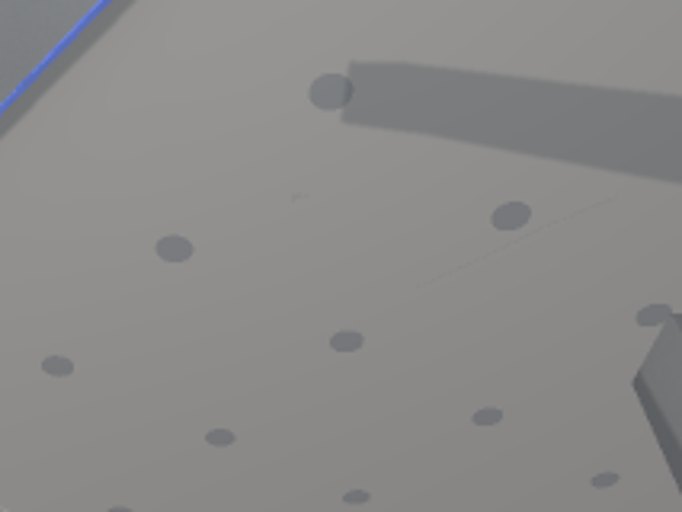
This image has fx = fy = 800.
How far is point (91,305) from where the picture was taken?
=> Around 7.8 inches
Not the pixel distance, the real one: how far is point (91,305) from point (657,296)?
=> Around 5.7 inches
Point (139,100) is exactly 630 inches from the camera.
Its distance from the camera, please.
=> About 6.2 inches, going by the photo. Is 630 inches a typo?
